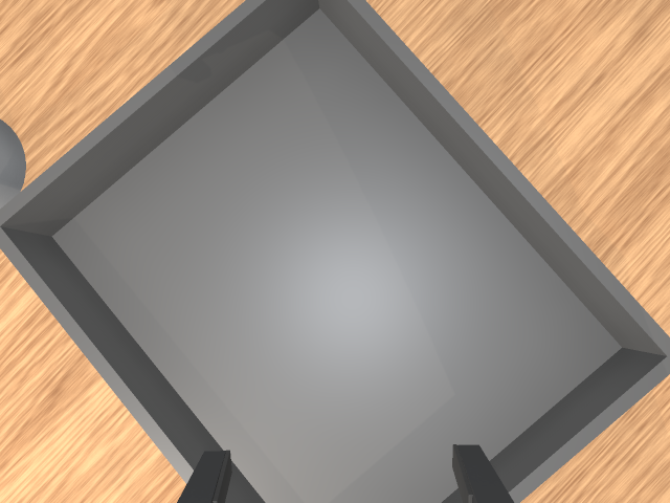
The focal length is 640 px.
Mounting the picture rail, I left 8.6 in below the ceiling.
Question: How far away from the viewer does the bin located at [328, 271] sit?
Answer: 15.7 in.

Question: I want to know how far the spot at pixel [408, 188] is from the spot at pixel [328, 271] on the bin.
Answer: 2.9 in.

